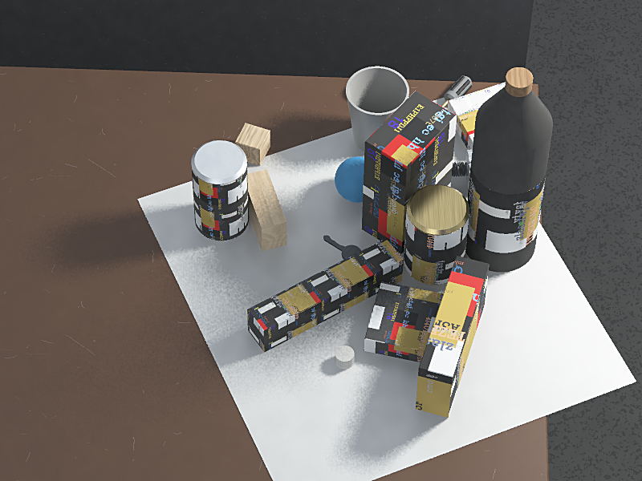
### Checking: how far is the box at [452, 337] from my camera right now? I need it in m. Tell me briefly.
Roughly 2.54 m.

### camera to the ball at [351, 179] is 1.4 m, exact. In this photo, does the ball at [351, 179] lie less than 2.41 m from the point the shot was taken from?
yep

